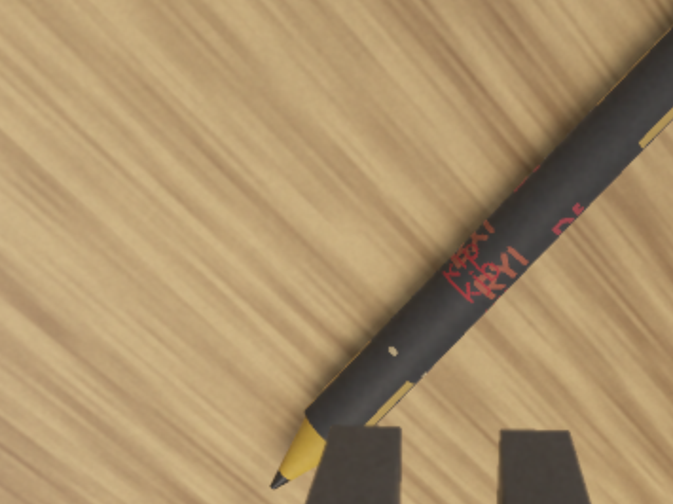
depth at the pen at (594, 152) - 199 mm
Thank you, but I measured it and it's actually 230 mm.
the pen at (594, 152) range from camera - 230 mm
